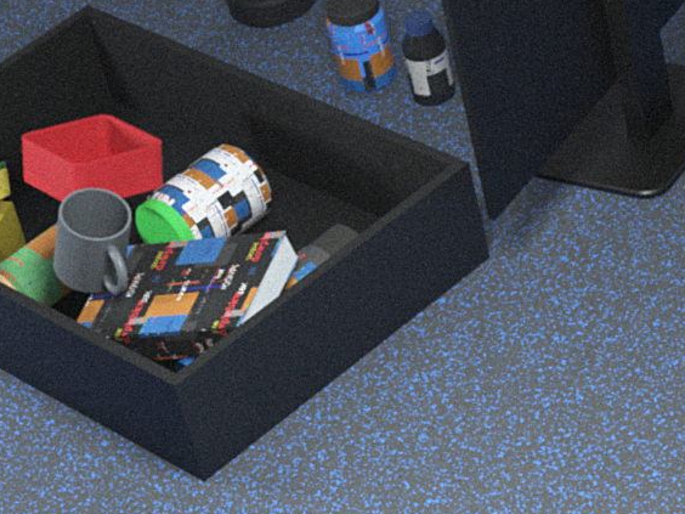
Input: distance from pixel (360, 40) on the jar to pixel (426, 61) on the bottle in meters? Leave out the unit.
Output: 0.08
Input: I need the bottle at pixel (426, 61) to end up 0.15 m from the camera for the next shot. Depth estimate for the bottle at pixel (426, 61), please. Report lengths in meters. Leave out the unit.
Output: 3.26
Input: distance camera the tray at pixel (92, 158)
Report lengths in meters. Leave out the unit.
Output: 3.19
